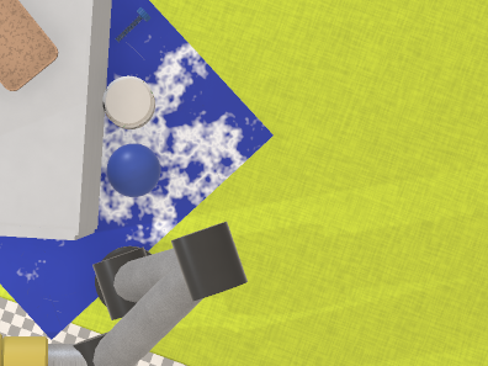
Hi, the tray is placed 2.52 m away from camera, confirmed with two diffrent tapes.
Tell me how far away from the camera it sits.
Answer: 2.52 m
